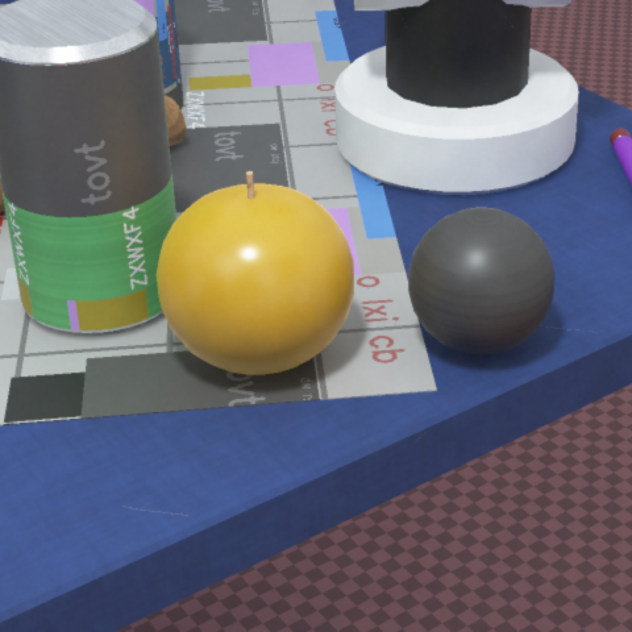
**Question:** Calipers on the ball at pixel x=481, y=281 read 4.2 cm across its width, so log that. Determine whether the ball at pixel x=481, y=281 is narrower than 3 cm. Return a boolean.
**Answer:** false

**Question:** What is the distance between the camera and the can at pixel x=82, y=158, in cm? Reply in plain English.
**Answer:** The can at pixel x=82, y=158 has a depth from the camera of 40.4 cm.

